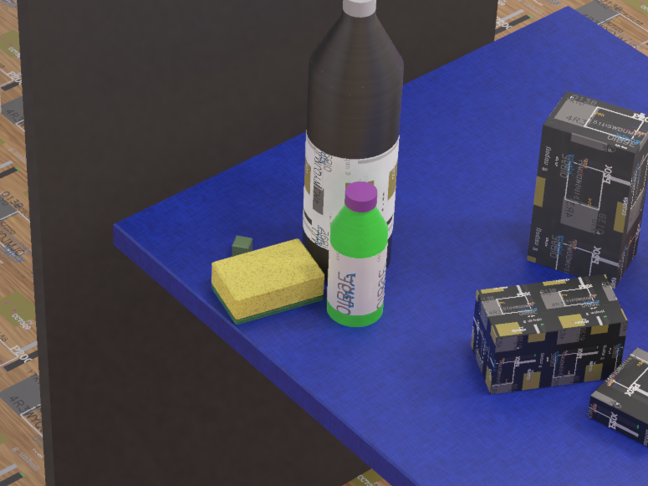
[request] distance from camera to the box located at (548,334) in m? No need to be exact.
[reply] About 2.2 m.
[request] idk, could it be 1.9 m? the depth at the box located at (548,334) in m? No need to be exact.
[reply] About 2.2 m.
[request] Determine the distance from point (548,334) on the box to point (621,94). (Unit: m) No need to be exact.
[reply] About 0.5 m.
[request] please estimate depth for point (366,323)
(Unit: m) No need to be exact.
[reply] About 2.3 m.
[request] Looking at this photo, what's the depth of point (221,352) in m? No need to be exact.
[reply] About 2.8 m.
